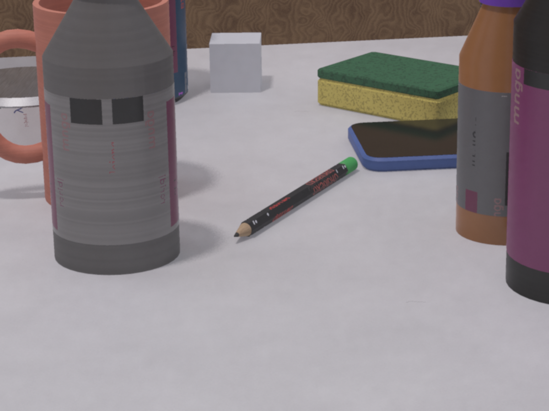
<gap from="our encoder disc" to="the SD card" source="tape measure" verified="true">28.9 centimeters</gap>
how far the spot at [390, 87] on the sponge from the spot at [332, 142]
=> Around 6.4 centimeters.
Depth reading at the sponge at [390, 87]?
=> Around 100.8 centimeters.
